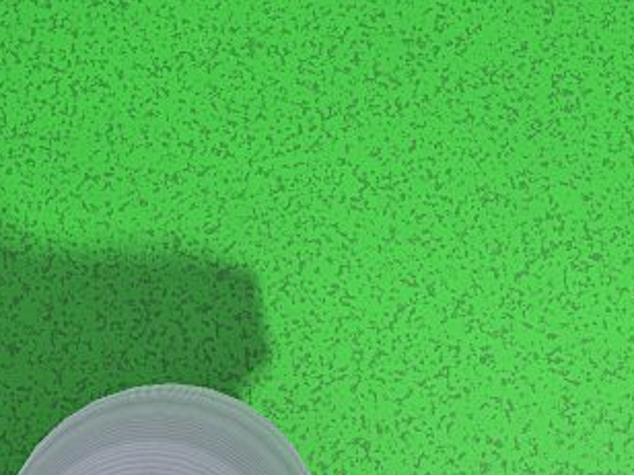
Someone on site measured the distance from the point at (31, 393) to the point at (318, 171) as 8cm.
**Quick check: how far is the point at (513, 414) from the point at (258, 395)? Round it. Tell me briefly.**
A straight line from the point at (513, 414) to the point at (258, 395) would be 6cm long.

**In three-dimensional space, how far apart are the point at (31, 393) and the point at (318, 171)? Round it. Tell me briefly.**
As the crow flies, the point at (31, 393) to the point at (318, 171) is 8cm.

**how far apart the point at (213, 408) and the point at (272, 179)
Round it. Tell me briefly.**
The straight-line distance between the point at (213, 408) and the point at (272, 179) is 6cm.

